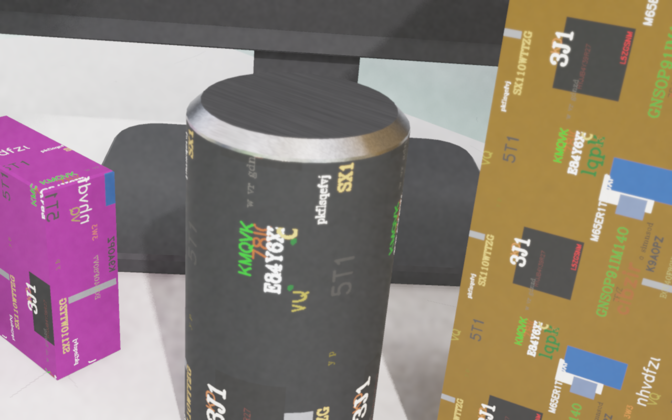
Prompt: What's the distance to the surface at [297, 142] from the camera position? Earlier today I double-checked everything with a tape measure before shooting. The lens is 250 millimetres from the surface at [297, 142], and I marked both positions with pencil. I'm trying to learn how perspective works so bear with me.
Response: 250 millimetres

